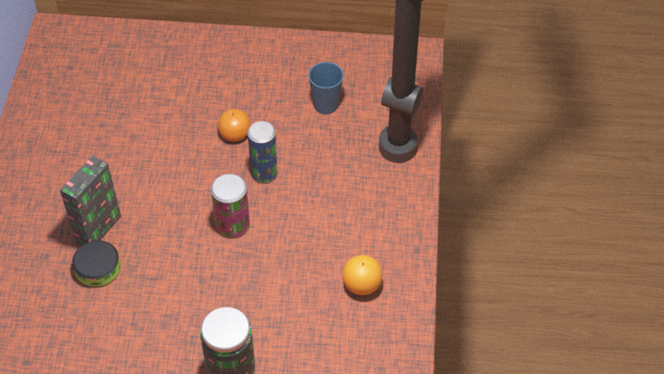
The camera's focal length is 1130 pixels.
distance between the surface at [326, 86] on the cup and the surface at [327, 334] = 57 centimeters
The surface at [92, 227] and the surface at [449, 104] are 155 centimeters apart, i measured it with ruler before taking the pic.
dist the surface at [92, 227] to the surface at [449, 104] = 155 centimeters
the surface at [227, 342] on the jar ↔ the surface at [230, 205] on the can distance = 30 centimeters
